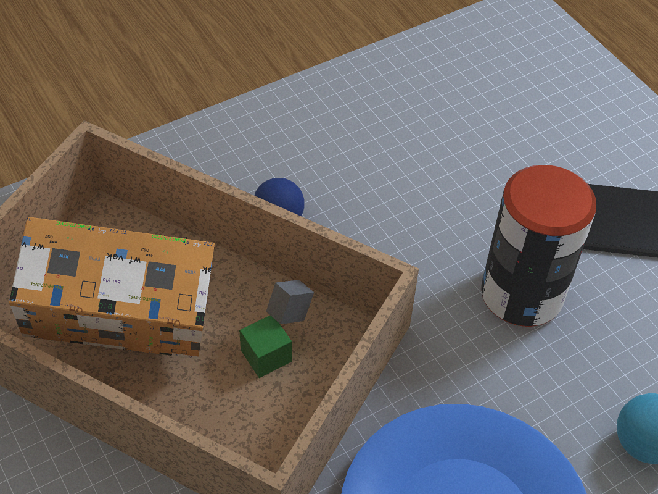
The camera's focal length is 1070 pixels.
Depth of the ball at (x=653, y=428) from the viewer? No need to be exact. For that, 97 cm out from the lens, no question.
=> 97 cm
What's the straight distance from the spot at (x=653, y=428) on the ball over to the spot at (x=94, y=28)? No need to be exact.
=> 201 cm
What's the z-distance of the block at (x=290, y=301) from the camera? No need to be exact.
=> 103 cm
